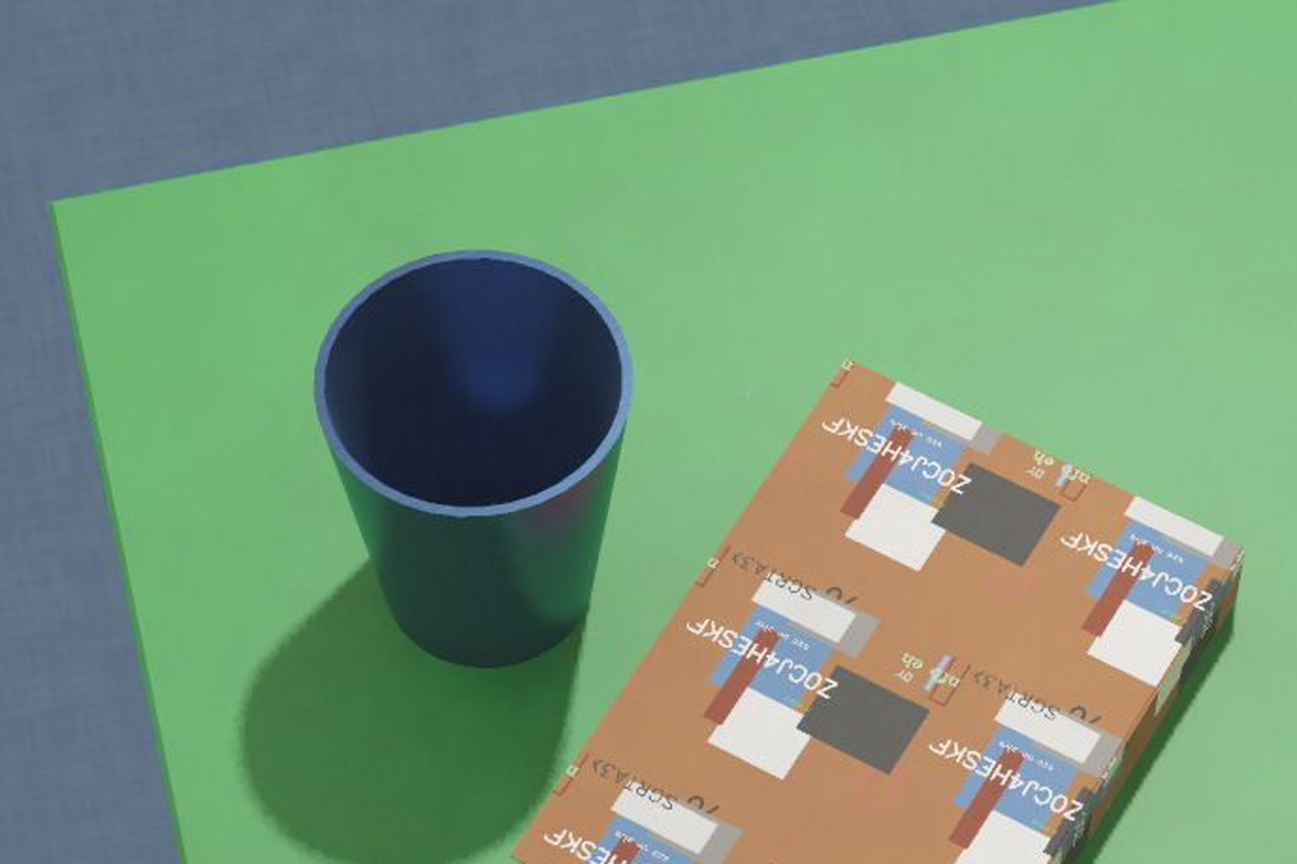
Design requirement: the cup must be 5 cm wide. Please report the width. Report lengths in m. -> 0.09 m
